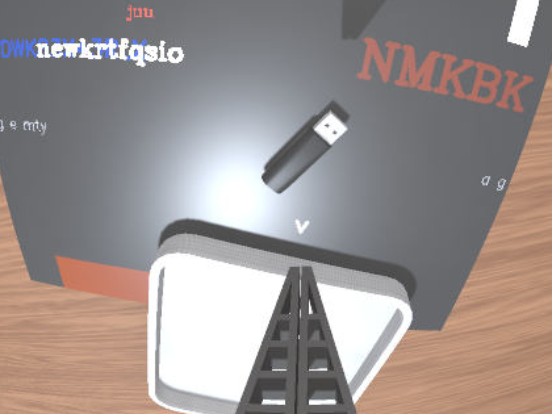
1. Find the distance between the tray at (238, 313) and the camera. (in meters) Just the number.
0.271
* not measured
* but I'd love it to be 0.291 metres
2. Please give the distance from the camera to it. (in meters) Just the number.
0.271
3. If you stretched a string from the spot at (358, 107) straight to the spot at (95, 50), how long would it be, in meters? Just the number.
0.137
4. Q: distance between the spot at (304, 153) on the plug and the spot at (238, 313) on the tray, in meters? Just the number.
0.13
